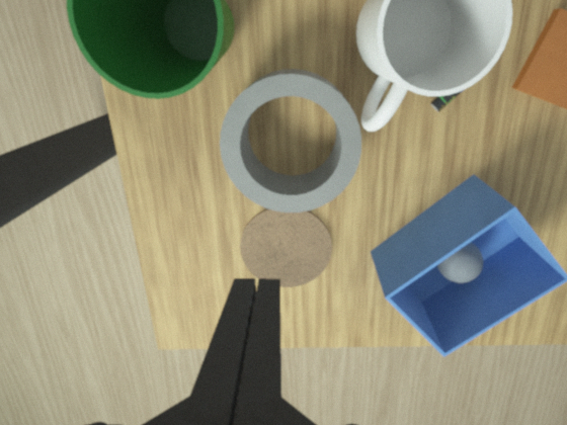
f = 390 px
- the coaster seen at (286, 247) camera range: 375 millimeters.
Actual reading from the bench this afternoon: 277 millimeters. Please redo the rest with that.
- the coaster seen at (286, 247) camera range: 277 millimeters.
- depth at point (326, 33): 221 millimeters.
